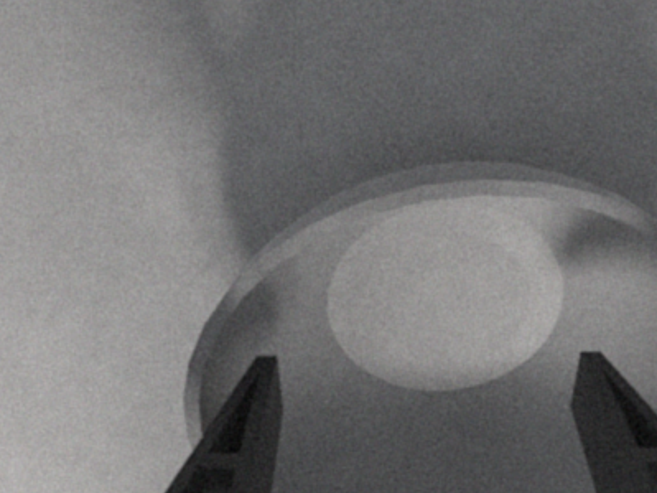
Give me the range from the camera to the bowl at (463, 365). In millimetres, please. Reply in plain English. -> Around 180 mm.
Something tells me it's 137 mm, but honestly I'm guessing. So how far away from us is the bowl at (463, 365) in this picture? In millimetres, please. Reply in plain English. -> It's 180 mm away.
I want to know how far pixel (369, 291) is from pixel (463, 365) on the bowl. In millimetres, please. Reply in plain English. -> About 37 mm.
